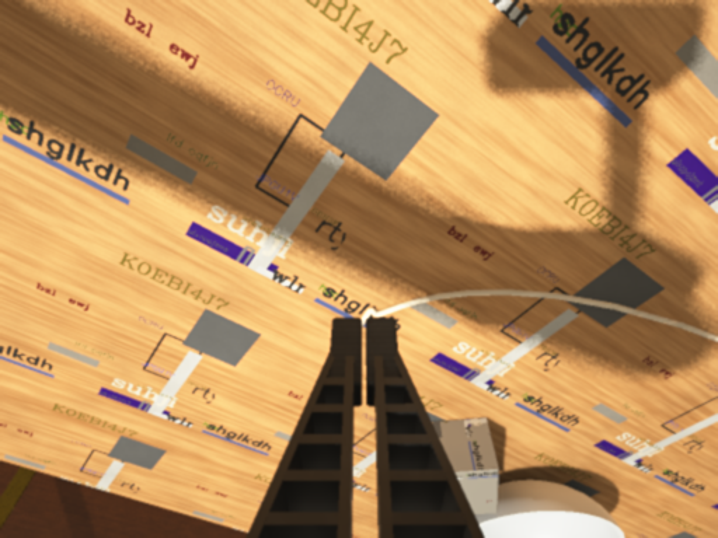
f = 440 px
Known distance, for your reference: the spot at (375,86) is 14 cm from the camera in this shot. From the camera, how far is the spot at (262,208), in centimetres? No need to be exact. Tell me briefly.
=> 17 cm from the camera.
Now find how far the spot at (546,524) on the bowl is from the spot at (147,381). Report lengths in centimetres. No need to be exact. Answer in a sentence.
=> I get 28 cm.
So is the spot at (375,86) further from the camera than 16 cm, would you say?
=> no
